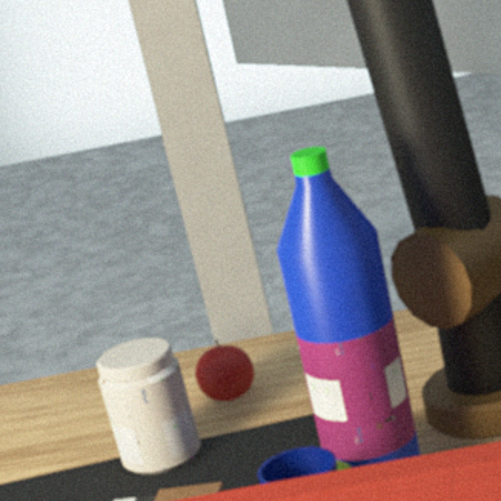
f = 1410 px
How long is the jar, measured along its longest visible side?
about 5.3 inches

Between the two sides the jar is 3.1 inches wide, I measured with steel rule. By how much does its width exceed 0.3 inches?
2.8 inches

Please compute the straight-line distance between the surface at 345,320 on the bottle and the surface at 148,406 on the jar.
about 10.3 inches

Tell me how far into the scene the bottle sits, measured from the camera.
about 46.9 inches

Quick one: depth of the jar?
about 53.4 inches

